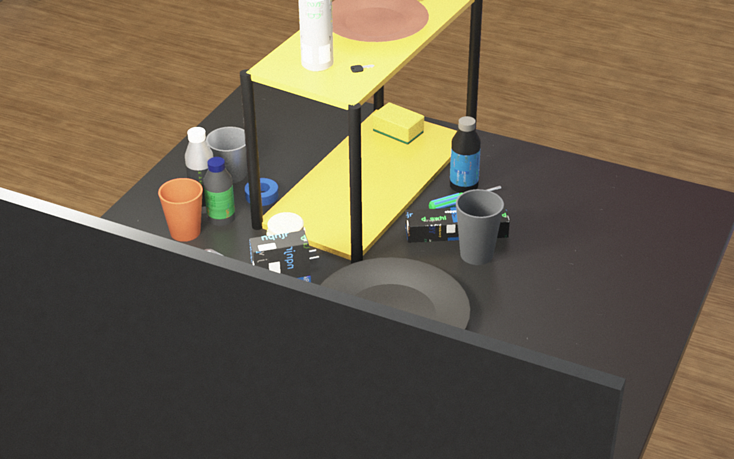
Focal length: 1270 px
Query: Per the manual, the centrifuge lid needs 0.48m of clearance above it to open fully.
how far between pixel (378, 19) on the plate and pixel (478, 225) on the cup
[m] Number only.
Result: 0.41
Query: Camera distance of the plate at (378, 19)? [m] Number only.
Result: 2.21
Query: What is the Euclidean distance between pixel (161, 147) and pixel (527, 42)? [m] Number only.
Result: 1.33
